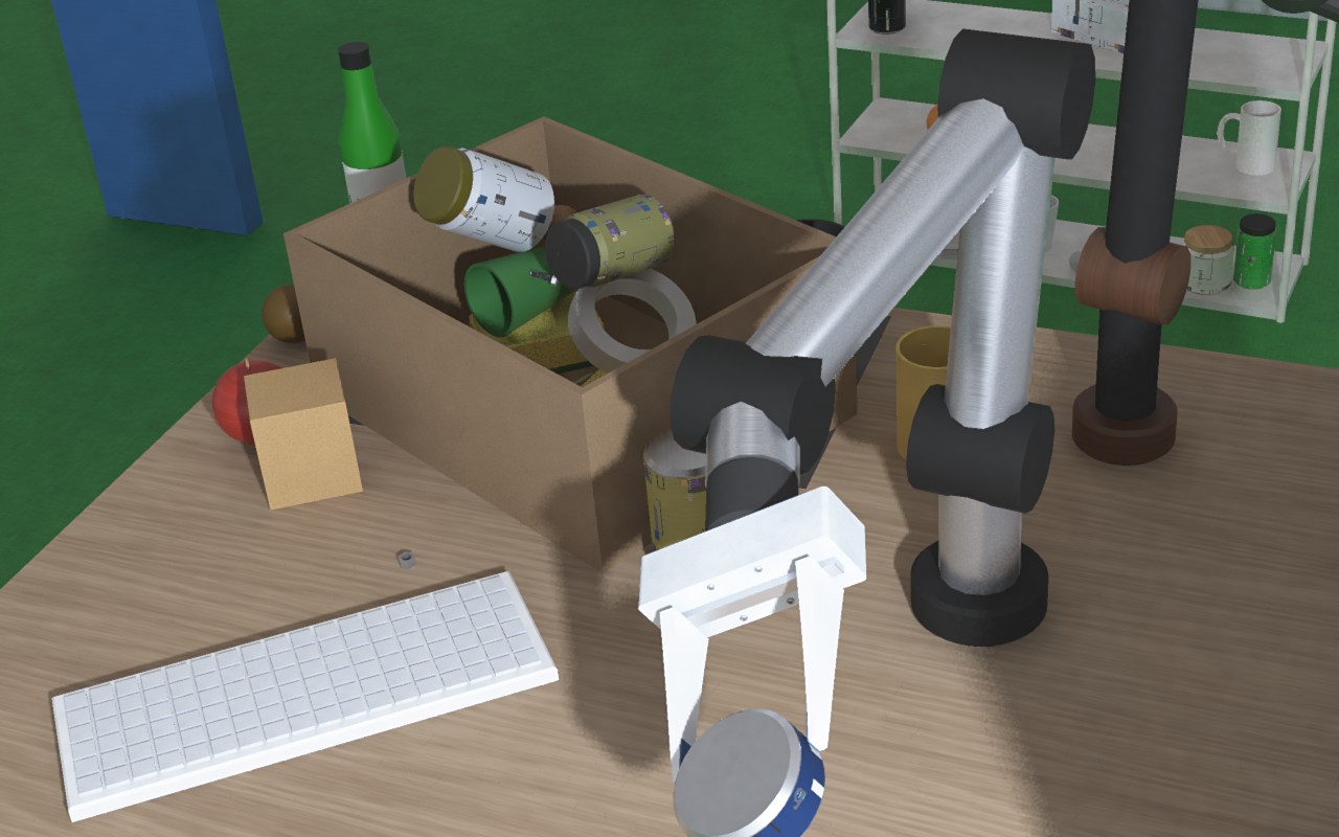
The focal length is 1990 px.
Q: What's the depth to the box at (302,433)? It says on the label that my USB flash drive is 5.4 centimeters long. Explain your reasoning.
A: Physical size: about 11.5 cm
Edges: (288, 368), (315, 500)
Size in pixels = sqrt((315 - 288)^2 + (500 - 368)^2) = 135 px
Distance = focal length * physical size / size in pixels = 1990 * 11.5 / 135 = 169.5 cm
